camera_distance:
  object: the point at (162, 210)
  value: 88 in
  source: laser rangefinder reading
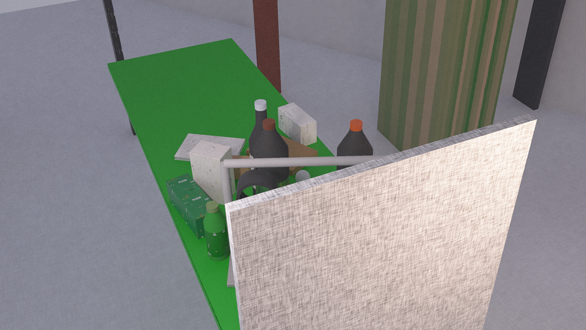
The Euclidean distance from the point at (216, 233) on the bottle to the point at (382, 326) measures 14 in.
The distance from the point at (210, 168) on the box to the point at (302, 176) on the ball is 8 in.
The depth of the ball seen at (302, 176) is 49 in.
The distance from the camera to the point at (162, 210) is 88 in.
